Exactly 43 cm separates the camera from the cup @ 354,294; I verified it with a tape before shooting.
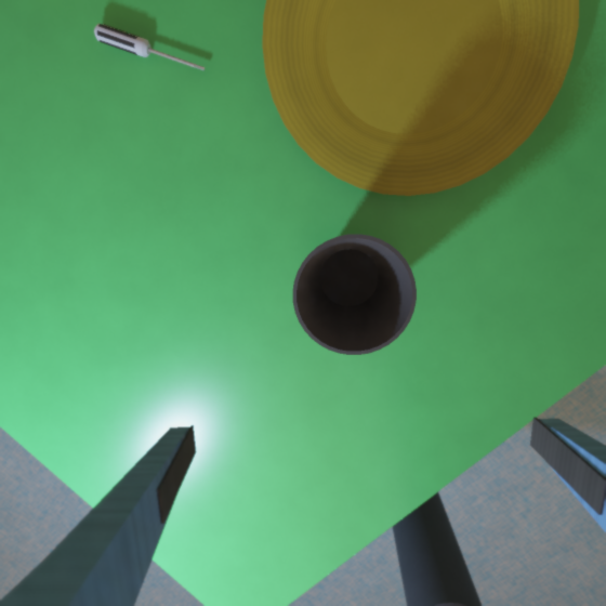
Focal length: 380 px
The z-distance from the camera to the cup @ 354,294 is 43 cm.
